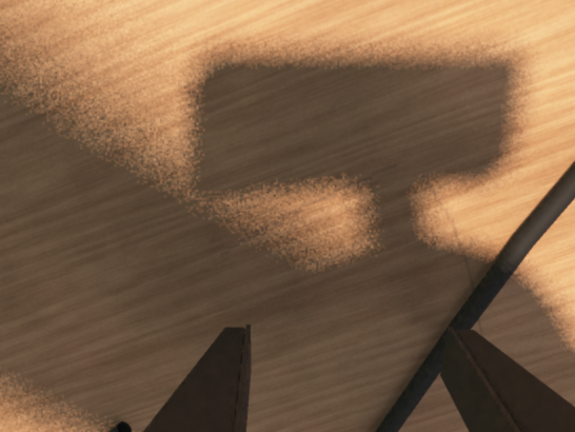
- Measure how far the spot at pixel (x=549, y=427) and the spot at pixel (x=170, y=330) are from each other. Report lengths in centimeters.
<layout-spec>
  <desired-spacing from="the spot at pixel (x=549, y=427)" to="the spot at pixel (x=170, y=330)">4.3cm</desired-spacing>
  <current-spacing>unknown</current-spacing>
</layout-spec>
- 7.9cm
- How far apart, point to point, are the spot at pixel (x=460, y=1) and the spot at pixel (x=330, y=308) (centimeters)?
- 7.1cm
